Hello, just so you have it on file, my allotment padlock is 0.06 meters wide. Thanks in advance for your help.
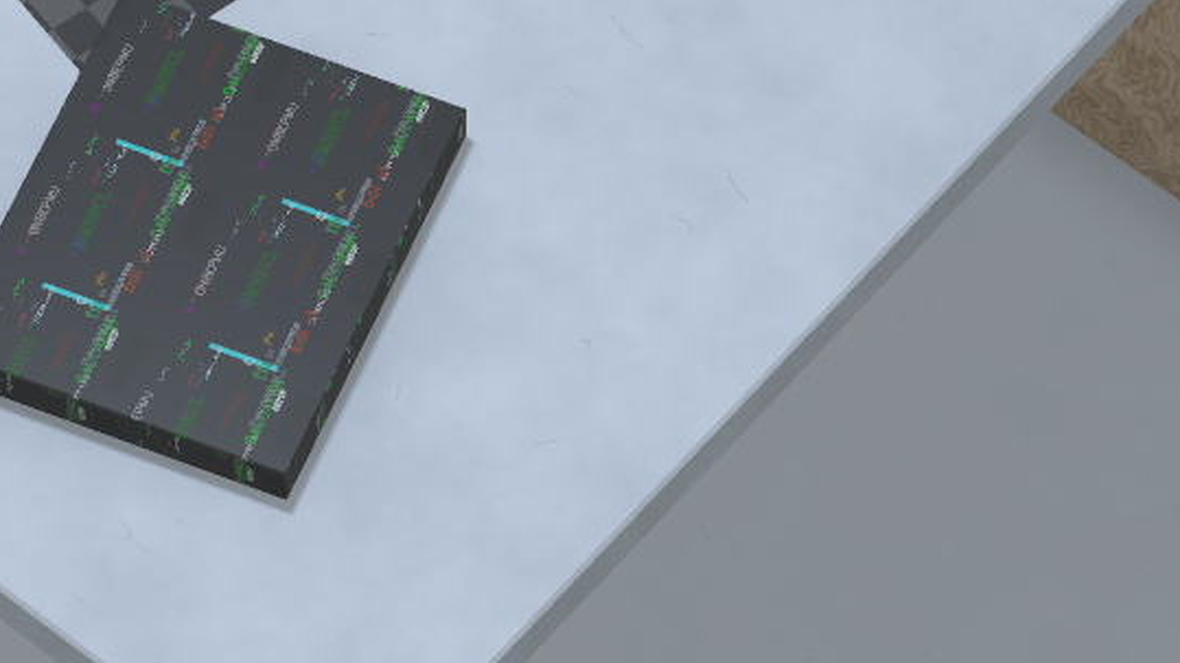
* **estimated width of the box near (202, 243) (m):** 0.16
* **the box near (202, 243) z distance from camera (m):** 4.28
